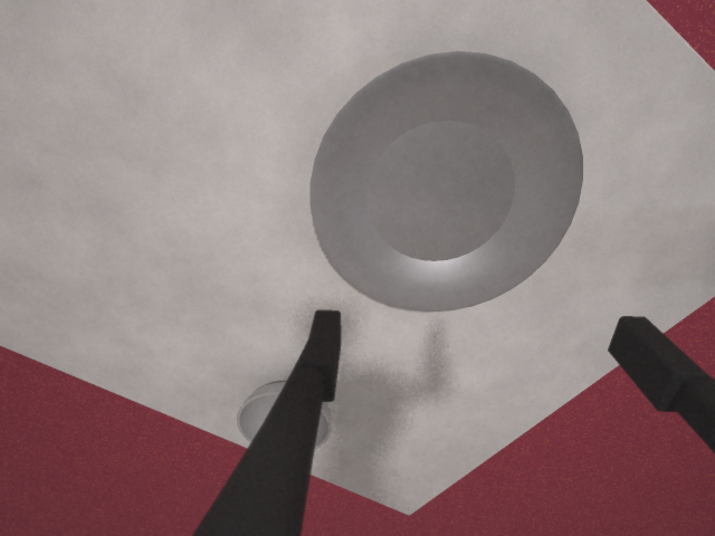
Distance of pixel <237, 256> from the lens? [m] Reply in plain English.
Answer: The z-distance from the camera to pixel <237, 256> is 0.33 m.
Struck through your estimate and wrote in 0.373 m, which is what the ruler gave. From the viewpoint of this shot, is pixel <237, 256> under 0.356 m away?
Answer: no
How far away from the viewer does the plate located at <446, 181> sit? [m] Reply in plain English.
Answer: The distance from the camera to the plate located at <446, 181> is 0.325 m.
